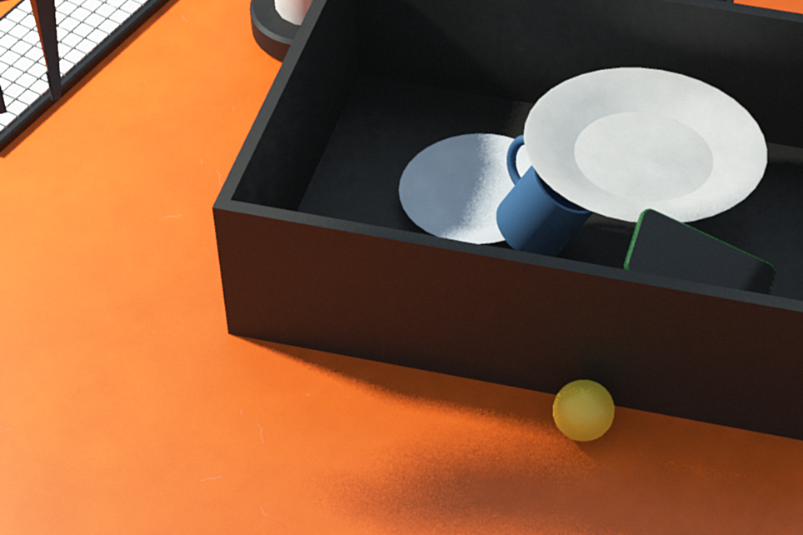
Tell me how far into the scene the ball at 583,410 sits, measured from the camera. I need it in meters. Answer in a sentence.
The ball at 583,410 is at a depth of 2.6 m.

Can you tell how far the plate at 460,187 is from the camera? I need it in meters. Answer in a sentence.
Seen from the camera, the plate at 460,187 lies at a depth of 2.88 m.

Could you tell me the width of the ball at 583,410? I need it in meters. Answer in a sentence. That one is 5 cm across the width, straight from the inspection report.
Edge to edge, the ball at 583,410 spans 0.05 m.

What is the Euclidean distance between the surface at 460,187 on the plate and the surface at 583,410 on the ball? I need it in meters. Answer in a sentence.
The segment joining the surface at 460,187 on the plate and the surface at 583,410 on the ball has a length of 0.33 m.

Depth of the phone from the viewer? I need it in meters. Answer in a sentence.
The distance between the lens and the phone is 2.43 m.

